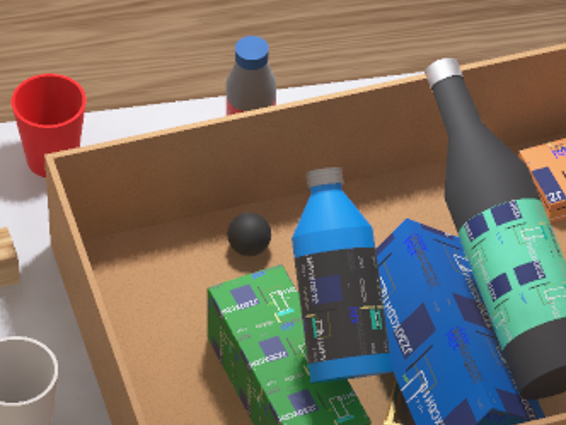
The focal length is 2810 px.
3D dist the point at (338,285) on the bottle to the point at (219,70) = 171 cm
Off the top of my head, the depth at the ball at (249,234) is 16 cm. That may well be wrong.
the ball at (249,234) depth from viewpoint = 250 cm
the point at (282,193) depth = 258 cm
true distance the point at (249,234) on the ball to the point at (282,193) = 9 cm
